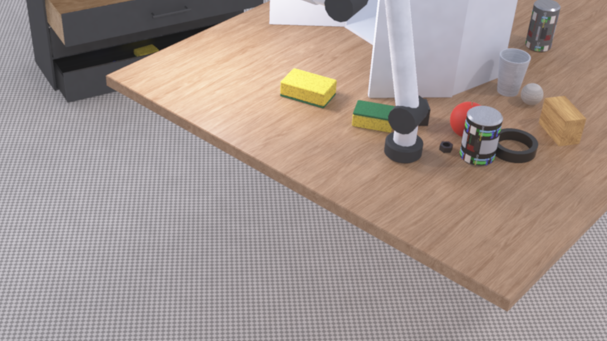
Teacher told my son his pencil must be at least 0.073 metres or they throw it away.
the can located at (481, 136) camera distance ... 1.9 metres
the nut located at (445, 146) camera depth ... 2 metres
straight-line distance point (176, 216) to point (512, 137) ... 1.5 metres
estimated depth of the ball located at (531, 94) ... 2.1 metres
